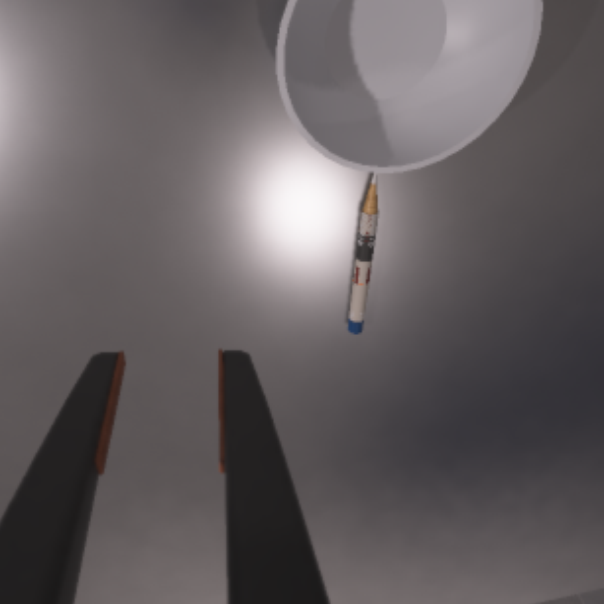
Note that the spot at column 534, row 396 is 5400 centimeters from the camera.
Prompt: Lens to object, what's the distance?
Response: I think there's been a mix-up: it looks like 39.6 centimeters, not 5400 centimeters.

